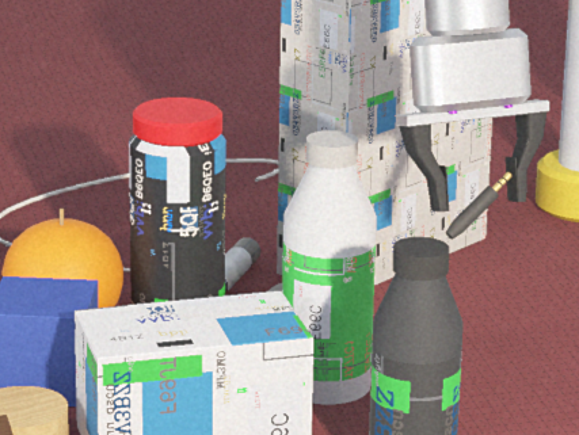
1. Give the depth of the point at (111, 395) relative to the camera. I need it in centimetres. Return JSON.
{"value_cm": 120.6}
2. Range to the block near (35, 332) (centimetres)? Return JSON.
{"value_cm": 129}
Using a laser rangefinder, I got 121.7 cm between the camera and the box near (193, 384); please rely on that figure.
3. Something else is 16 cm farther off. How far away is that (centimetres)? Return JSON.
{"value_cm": 137.7}
